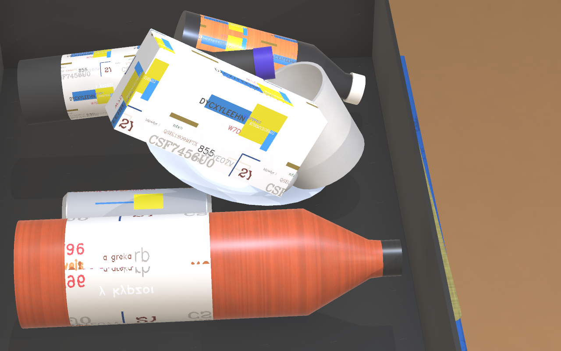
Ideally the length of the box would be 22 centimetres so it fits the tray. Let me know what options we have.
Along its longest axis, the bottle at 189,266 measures 31 centimetres.
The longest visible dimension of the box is 17 centimetres.
